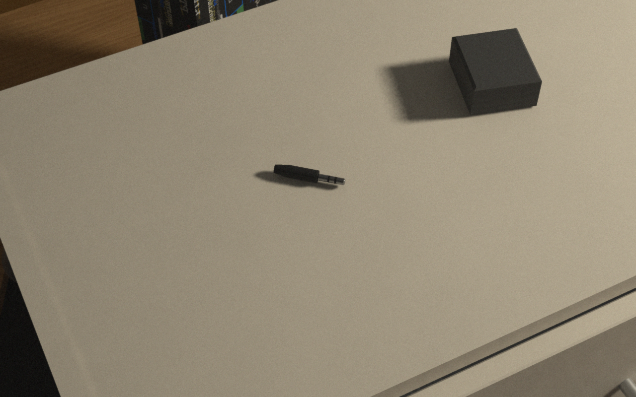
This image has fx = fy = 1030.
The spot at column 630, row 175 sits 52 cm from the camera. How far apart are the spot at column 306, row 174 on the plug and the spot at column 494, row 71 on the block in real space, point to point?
11 cm.
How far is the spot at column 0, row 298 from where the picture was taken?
88 cm.
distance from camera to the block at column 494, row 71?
54 cm.
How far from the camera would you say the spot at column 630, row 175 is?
52 cm.
